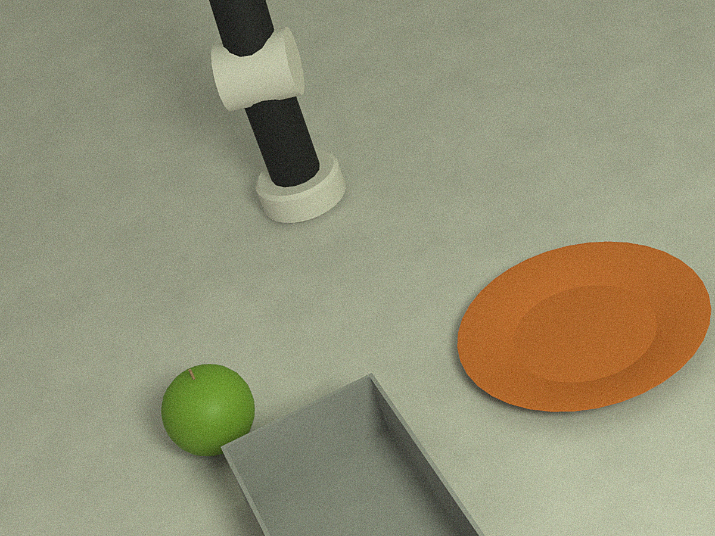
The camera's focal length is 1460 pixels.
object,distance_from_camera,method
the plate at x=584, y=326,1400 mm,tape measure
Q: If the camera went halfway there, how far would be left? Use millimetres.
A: 700 mm
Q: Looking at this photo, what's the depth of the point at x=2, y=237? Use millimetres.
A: roughly 1837 mm
